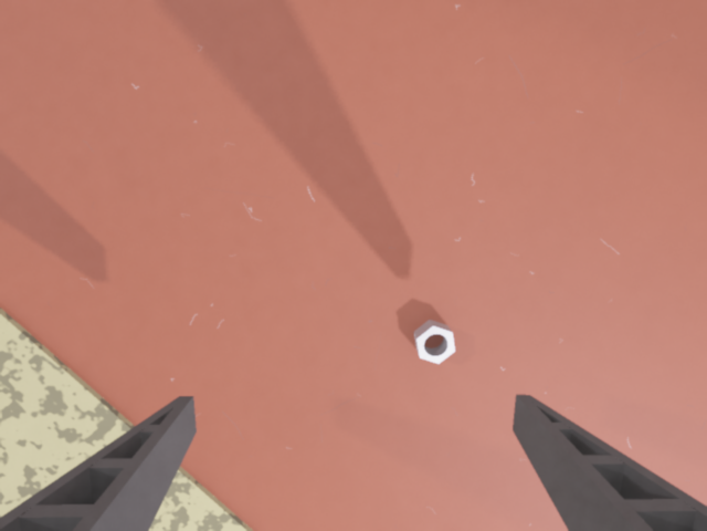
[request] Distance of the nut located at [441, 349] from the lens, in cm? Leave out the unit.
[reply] 16.1
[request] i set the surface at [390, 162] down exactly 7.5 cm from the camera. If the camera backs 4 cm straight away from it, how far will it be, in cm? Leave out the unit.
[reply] 11.5
